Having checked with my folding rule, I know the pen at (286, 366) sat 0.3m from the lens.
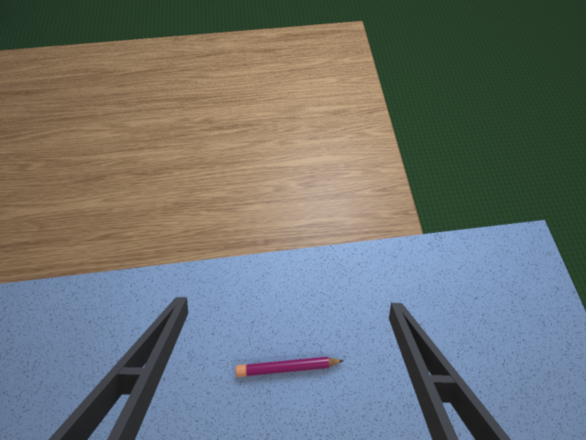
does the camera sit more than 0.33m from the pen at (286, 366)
no

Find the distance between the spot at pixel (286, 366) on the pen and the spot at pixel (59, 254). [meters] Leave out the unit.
0.23

